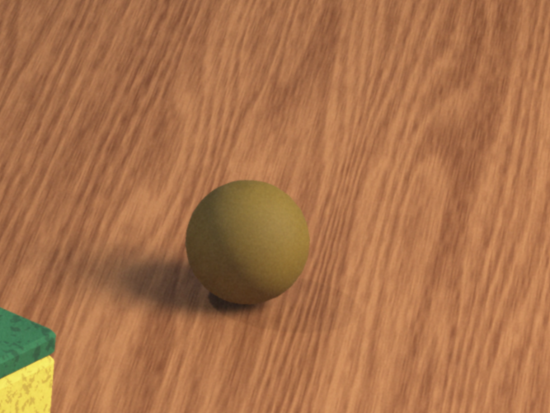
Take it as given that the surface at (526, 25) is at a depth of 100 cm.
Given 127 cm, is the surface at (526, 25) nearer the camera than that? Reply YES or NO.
YES
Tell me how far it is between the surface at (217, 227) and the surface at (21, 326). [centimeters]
It comes to 6 cm.
